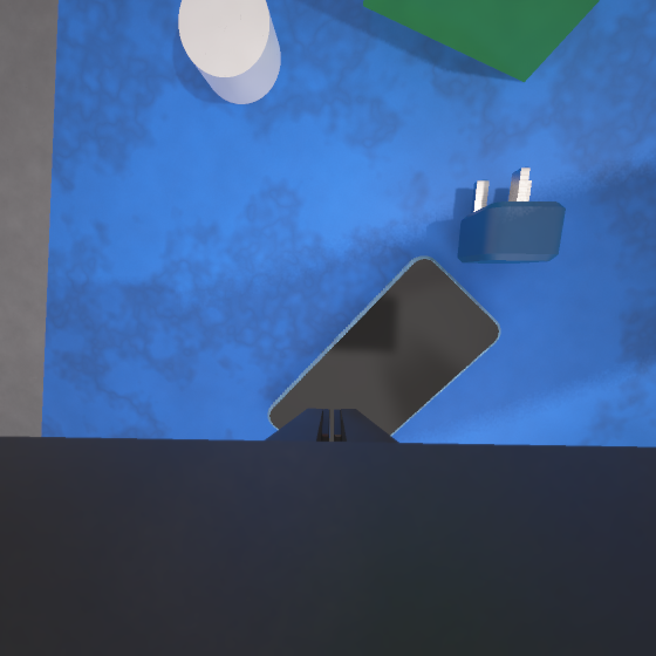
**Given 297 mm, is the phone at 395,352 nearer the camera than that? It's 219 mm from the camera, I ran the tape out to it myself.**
Yes.

